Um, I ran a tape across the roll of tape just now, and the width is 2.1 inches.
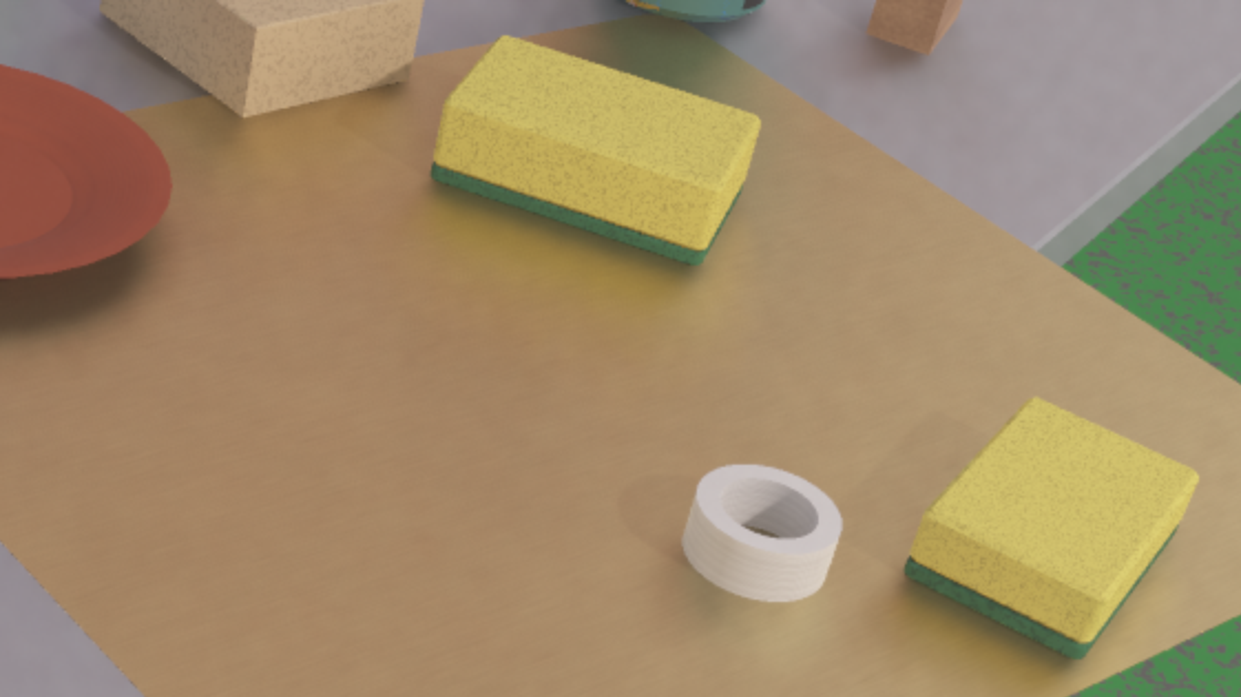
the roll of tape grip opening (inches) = 2.1
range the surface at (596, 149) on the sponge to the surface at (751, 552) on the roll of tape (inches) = 10.3
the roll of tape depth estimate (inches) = 35.4
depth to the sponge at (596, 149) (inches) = 42.8
